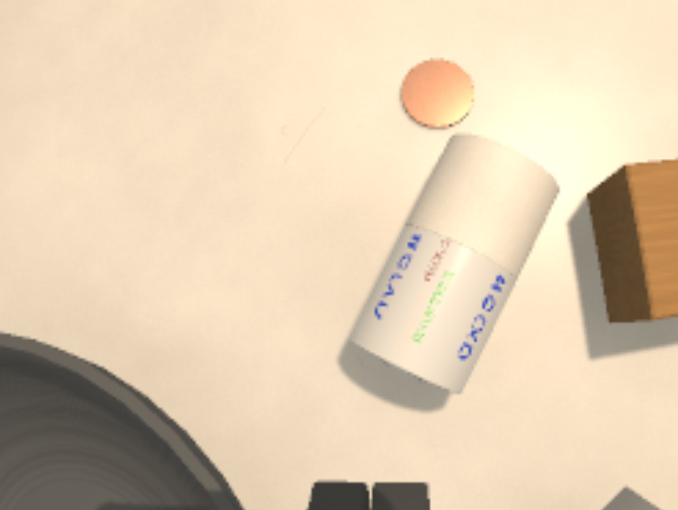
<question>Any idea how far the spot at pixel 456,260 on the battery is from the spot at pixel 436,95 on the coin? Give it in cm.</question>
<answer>About 6.1 cm</answer>
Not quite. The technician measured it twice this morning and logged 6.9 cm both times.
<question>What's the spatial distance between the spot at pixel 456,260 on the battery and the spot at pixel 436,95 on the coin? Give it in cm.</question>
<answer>6.9 cm</answer>
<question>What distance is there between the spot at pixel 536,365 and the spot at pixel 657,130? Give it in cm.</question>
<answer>About 9.2 cm</answer>
